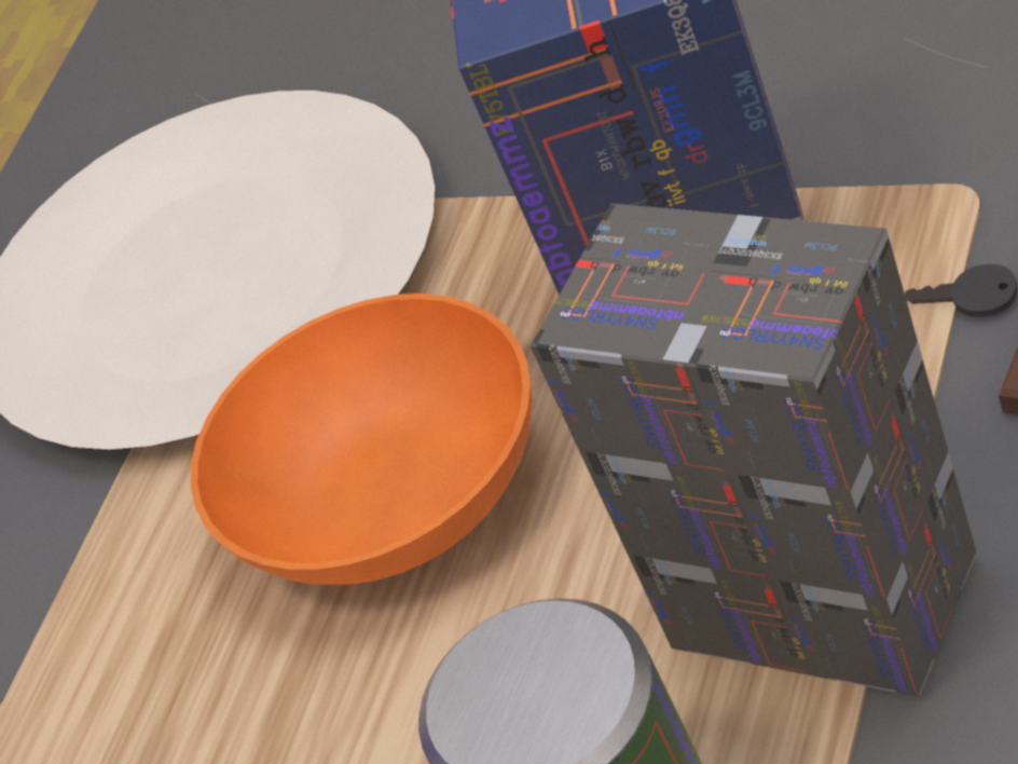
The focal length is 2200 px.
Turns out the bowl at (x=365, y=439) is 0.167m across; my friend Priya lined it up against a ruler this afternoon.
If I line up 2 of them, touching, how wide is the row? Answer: 0.334m
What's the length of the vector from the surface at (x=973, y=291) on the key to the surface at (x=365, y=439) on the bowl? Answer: 0.306m
